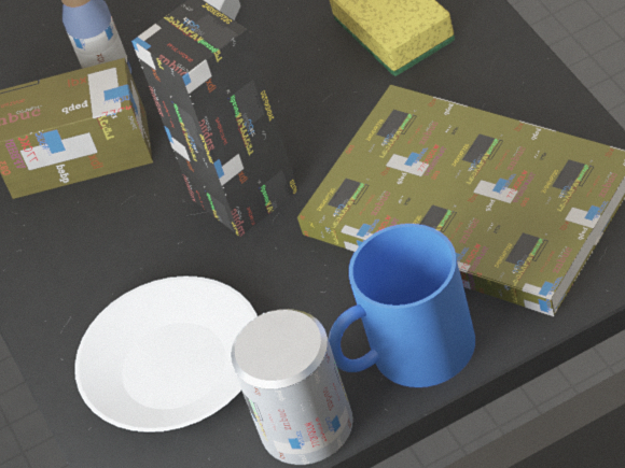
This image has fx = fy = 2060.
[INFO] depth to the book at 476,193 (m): 1.7
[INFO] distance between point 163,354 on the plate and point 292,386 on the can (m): 0.2
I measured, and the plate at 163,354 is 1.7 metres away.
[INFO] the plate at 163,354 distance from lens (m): 1.7
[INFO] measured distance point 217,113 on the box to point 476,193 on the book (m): 0.2
